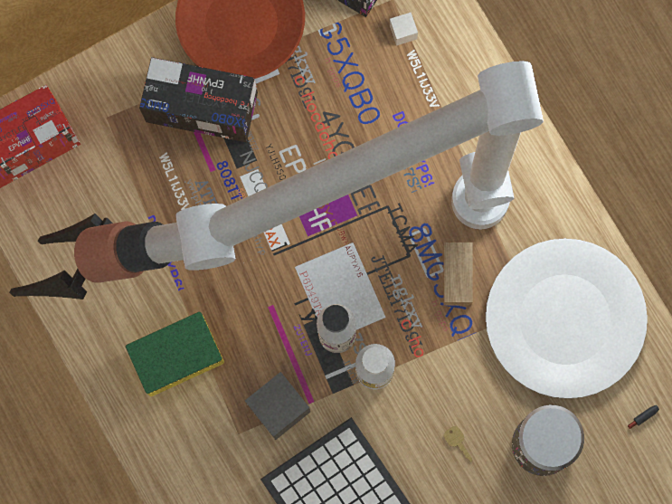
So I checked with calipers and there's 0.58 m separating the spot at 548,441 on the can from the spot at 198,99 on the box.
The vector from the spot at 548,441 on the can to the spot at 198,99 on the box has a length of 0.58 m.
